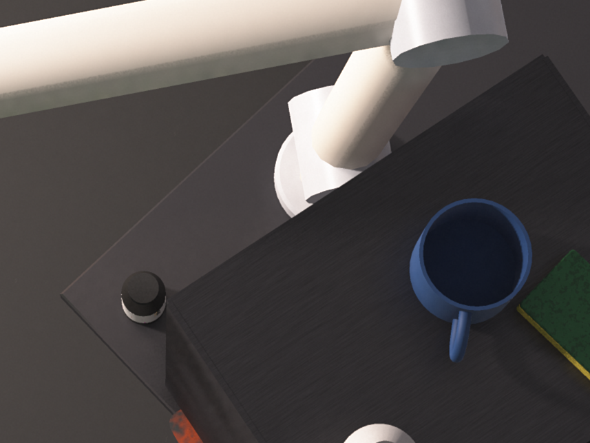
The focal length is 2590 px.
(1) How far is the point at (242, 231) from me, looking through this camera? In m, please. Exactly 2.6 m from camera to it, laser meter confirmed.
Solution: 2.6 m
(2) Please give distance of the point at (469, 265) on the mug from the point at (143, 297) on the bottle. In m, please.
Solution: around 0.52 m
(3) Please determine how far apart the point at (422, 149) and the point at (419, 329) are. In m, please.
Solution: around 0.15 m
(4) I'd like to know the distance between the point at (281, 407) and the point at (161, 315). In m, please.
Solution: around 0.57 m
